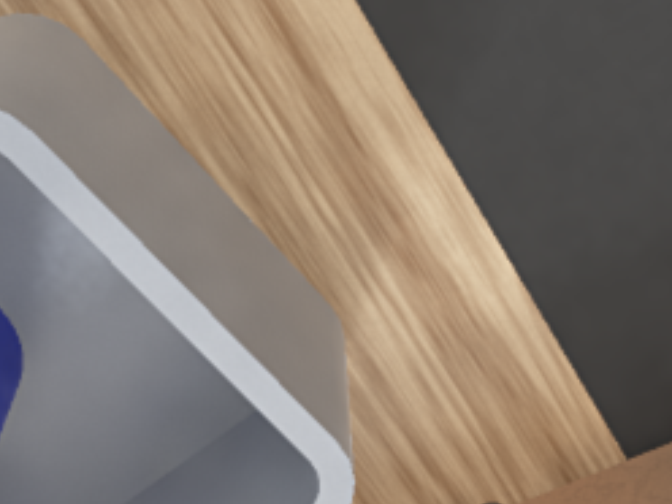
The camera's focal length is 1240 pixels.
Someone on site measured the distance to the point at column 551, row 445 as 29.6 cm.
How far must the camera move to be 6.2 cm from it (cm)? 23.4 cm
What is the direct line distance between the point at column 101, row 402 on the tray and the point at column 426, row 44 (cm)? 11 cm
